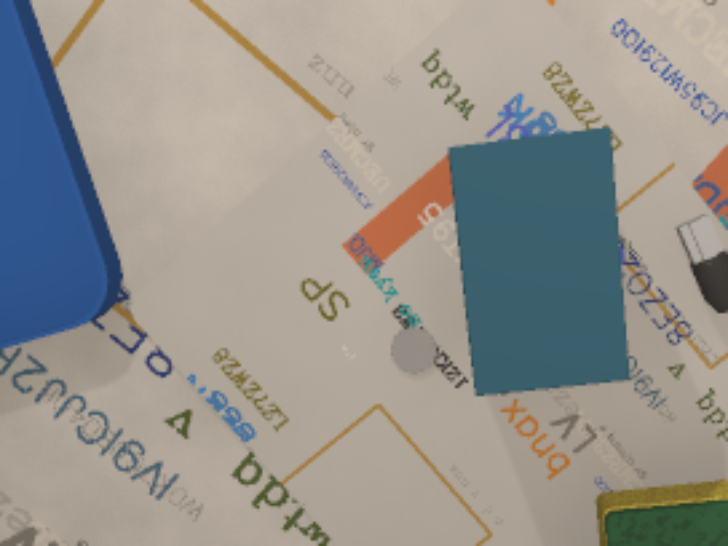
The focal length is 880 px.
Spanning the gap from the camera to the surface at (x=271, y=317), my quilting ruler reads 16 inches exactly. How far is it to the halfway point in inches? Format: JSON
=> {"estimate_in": 8}
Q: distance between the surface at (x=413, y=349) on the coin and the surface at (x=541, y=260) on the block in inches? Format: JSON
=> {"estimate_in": 4.1}
